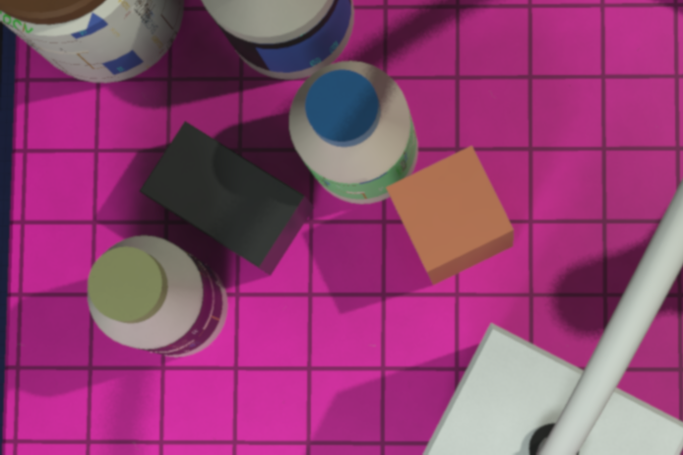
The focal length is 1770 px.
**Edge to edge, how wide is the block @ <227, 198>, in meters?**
0.038

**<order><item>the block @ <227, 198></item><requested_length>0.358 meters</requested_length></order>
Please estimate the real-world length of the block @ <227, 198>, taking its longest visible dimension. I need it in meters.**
0.071

